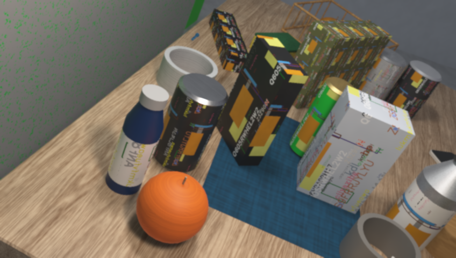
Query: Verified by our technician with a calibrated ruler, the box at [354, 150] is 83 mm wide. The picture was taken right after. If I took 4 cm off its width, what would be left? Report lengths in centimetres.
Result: It works out to 4.3 cm.
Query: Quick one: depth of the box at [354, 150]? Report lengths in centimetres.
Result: 50.9 cm from the camera.
